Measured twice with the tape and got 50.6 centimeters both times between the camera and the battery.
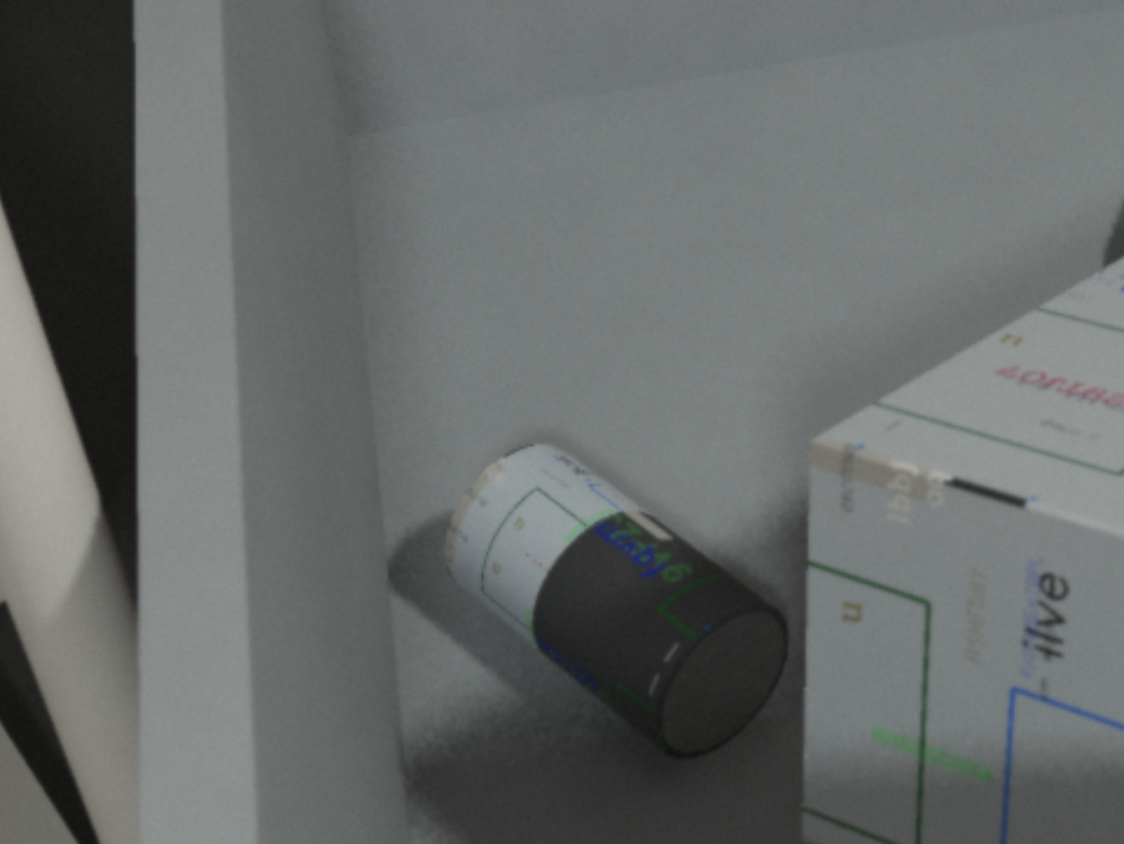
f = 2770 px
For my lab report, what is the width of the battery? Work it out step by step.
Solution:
Depth ≈ 50.6 cm (given)
Edges: (563, 667), (667, 529)
Apparent size = √((667 − 563)² + (667 − 529)²) = 173 px
Real size = depth × apparent size / focal length = 50.6 × 173 / 2770 = 3.2 cm
